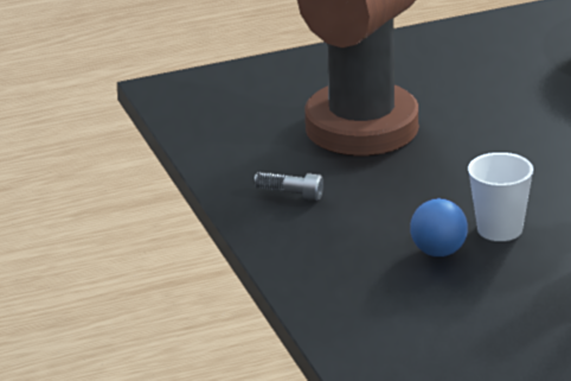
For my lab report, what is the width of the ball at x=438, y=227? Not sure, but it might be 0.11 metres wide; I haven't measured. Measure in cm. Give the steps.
Distance ~ 342.4 cm
Opposite edges: (411, 227), (467, 227)
Size in pixels = 467 - 411 = 56 px
Focal length ~ 2960 px
Actual size = distance * size in pixels / focal length = 342.4 * 56 / 2960 = 6.5 cm
